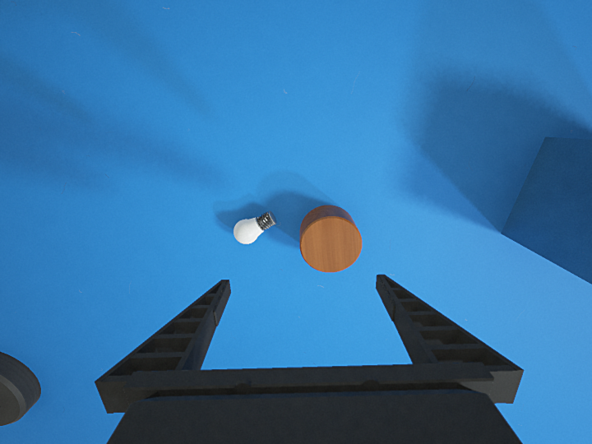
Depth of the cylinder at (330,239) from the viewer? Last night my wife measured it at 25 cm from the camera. 25 cm
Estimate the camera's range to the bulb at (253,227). Around 26.5 cm
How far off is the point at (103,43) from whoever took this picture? Around 23.1 cm
